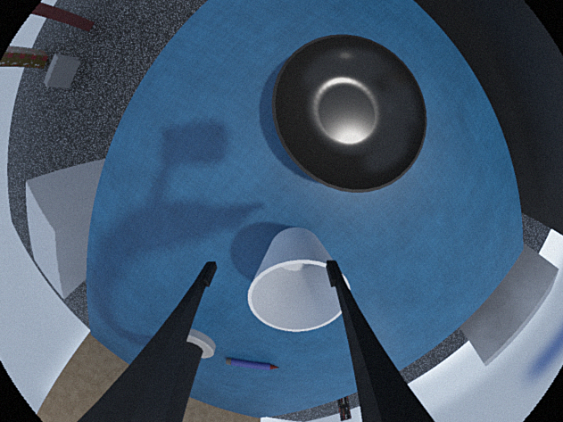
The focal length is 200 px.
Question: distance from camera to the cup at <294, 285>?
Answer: Somewhere near 22.8 centimetres.

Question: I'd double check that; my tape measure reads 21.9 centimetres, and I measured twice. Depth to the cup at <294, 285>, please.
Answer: The camera is 21.9 centimetres from the cup at <294, 285>.

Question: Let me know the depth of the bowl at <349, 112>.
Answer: 17.7 centimetres from the camera.

